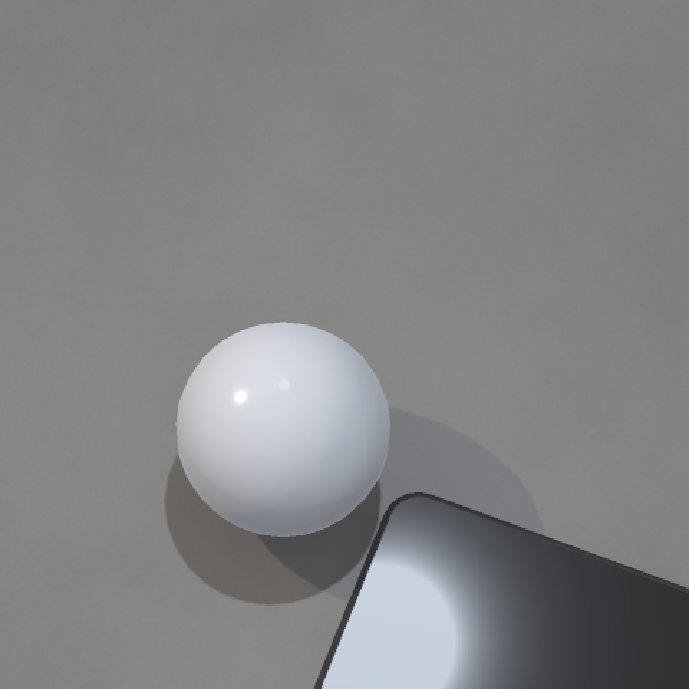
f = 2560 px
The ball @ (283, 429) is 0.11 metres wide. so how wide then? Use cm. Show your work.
Actual size = 11.0 cm (from the question)
There's nothing to calculate: the width is 11.0 cm.
